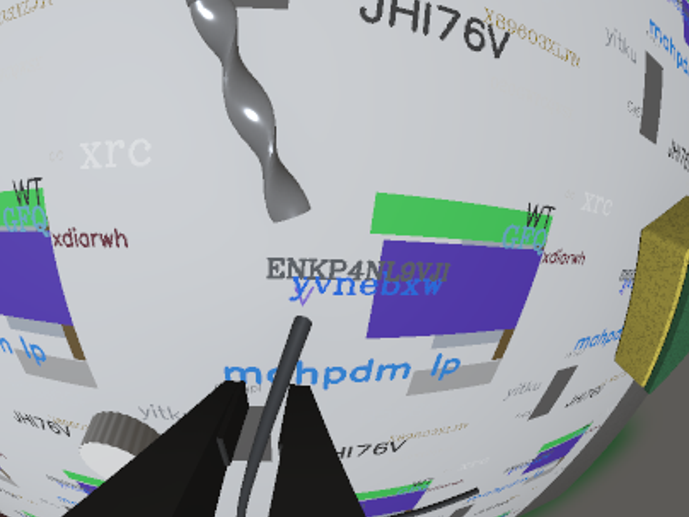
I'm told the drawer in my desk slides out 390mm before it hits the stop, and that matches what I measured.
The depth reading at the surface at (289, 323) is 88mm.
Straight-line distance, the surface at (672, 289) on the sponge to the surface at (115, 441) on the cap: 232mm.
